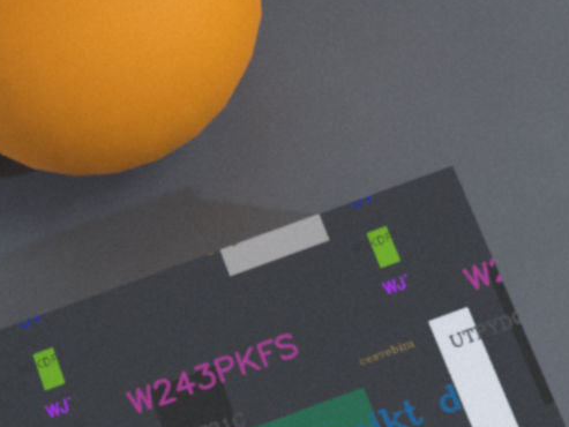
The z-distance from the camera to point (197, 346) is 20 inches.
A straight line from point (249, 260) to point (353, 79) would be 3 inches long.
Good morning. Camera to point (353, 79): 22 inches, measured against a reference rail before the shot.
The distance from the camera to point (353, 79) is 22 inches.
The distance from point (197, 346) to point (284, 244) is 1 inch.
